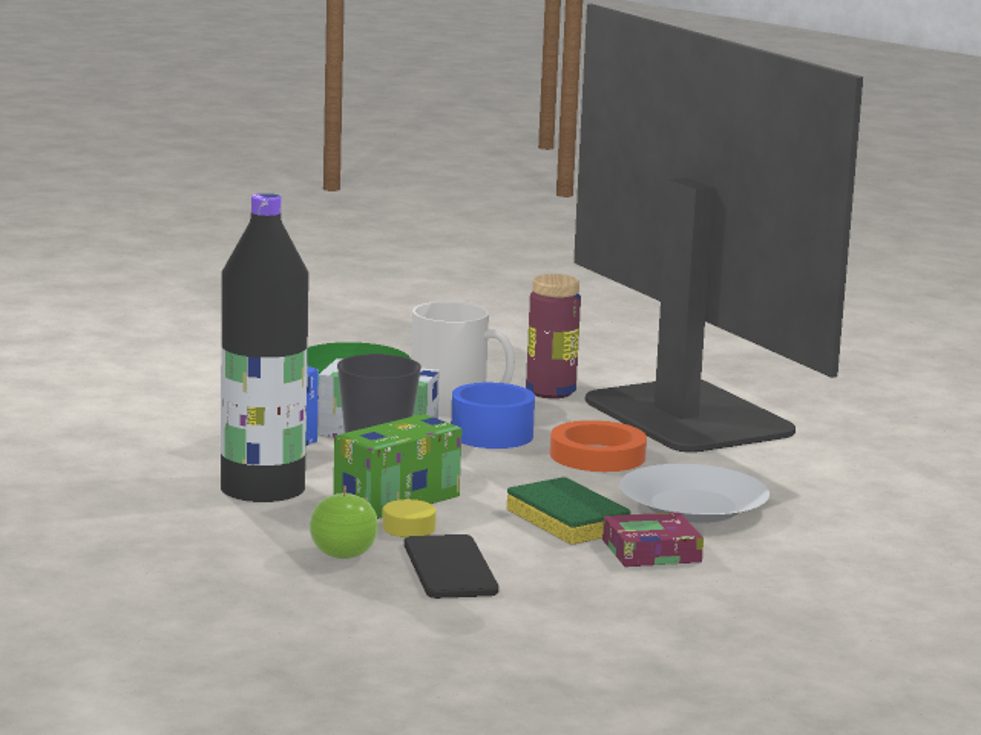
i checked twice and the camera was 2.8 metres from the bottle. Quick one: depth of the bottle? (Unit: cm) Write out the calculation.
Distance ~ 280.0 cm (as stated)
So the depth is 280.0 cm.
